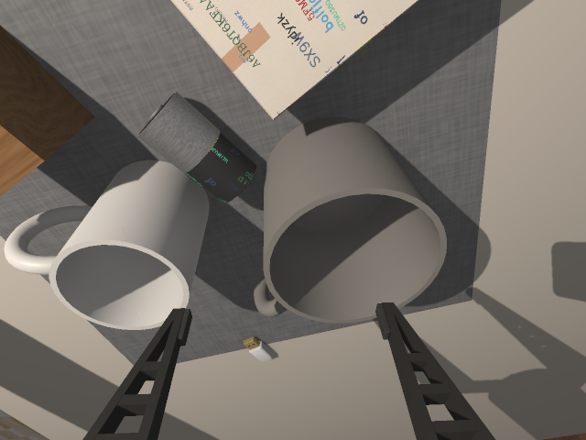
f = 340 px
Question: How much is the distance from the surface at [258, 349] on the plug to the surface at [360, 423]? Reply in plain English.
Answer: Going straight from the surface at [258, 349] on the plug to the surface at [360, 423] covers 24.7 centimetres.

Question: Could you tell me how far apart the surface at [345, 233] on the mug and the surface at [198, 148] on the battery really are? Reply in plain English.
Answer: The Euclidean distance from the surface at [345, 233] on the mug to the surface at [198, 148] on the battery measures 12.5 centimetres.

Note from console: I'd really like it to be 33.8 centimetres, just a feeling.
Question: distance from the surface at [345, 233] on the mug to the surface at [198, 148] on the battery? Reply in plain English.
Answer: Measured point to point, the surface at [345, 233] on the mug and the surface at [198, 148] on the battery are 12.5 centimetres apart.

